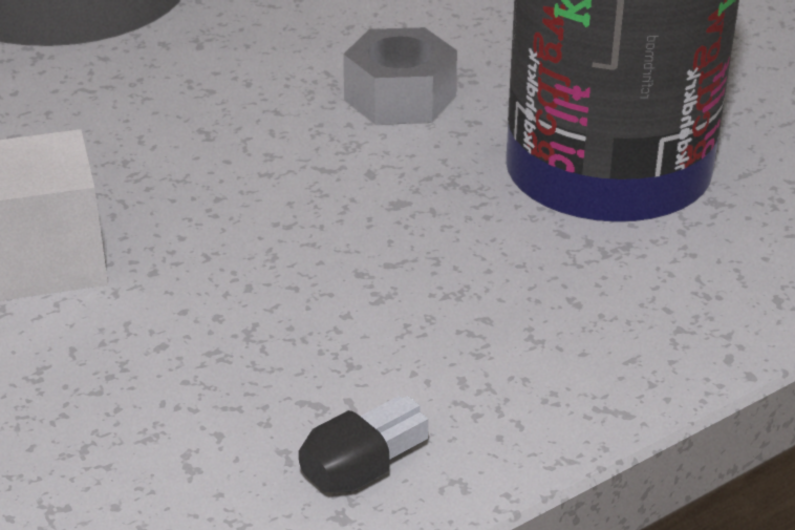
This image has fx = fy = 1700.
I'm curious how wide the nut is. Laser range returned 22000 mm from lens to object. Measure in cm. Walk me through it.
22000 mm can't be right, so I'll go by the picture.
Depth ≈ 54.9 cm
Edges: (344, 77), (456, 74)
Size in pixels = √((456 − 344)² + (77 − 74)²) = 112 px
Physical size = depth × size in pixels / focal length = 54.9 × 112 / 1700 = 3.6 cm
